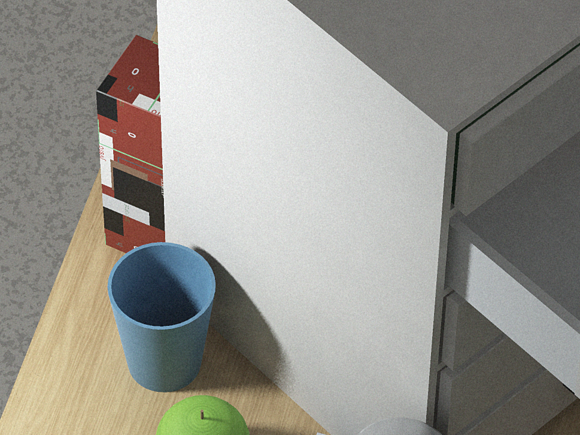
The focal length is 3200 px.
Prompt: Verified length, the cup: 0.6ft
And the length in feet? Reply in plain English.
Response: According to the information above, 0.6ft.

